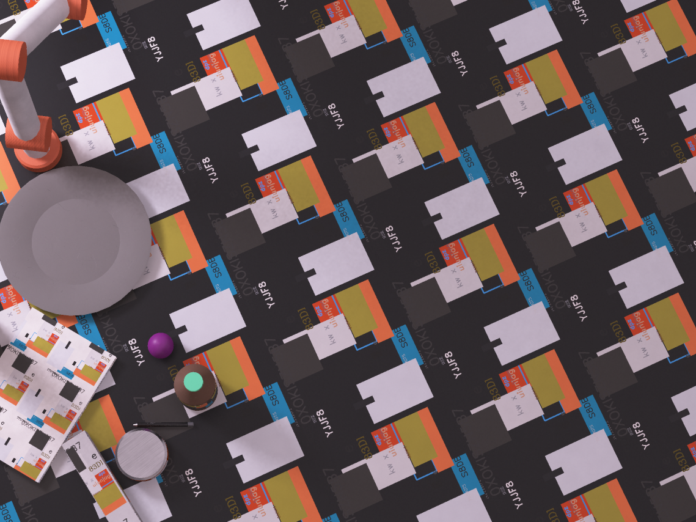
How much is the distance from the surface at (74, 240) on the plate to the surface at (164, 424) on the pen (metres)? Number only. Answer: 0.35
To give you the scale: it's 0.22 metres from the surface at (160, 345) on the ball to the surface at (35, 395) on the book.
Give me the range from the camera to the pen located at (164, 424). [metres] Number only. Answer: 2.47
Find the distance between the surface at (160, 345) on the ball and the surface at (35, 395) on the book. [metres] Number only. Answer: 0.22
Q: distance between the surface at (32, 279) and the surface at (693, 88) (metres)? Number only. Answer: 1.17
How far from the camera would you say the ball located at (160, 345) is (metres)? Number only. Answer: 2.46
